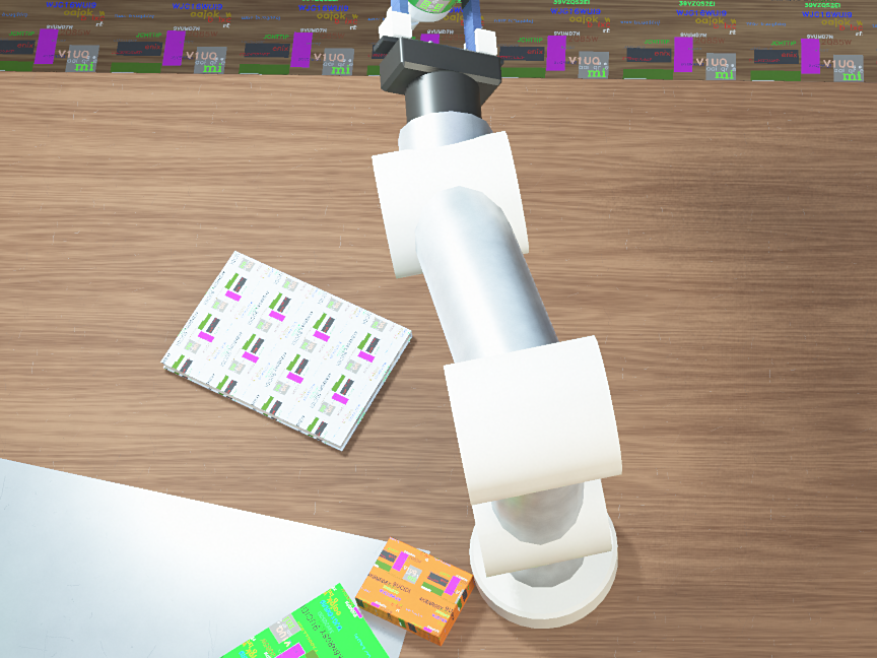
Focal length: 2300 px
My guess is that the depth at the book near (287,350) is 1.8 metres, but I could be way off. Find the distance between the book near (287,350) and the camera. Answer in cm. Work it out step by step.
True size: about 21.1 cm
Edges: (198, 307), (377, 391)
Apparent size = sqrt((377 - 198)^2 + (391 - 307)^2) = 198 px
Distance from the camera = focal length * true size / apparent size = 2300 * 21.1 / 198 = 245.1 cm
